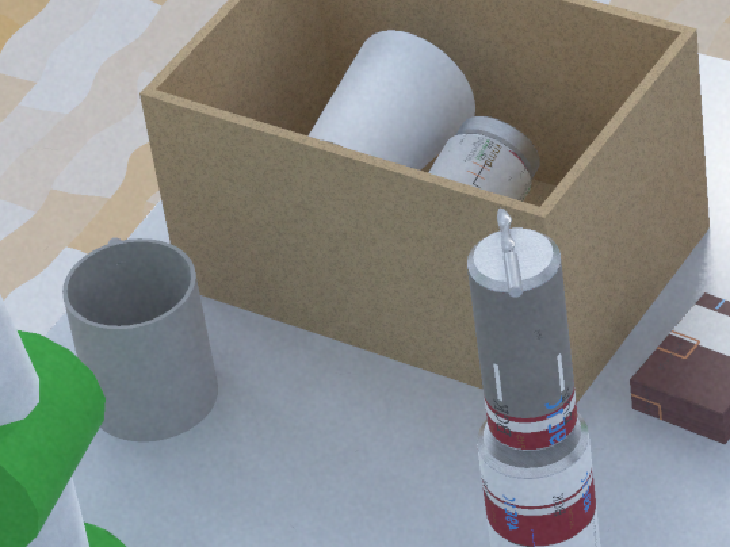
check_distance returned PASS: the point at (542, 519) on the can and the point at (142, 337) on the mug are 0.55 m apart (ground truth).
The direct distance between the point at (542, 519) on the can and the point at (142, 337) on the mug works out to 0.55 m.
